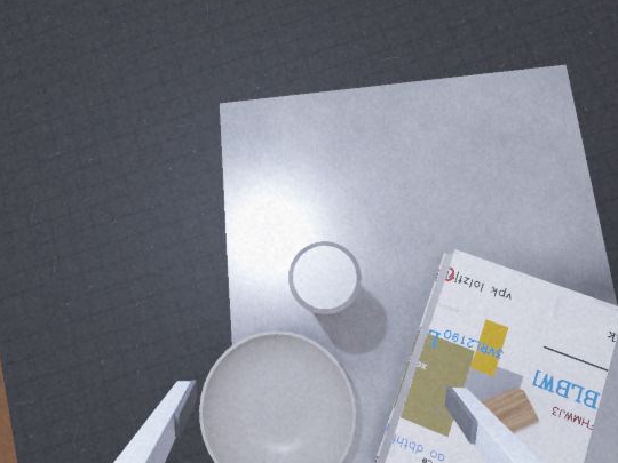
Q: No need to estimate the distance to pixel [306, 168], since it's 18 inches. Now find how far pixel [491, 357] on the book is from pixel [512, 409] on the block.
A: Roughly 2 inches
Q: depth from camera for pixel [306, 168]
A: 18 inches
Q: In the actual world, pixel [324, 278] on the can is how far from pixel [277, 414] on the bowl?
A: Roughly 8.4 inches
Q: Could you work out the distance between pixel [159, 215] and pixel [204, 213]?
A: Roughly 2.3 inches
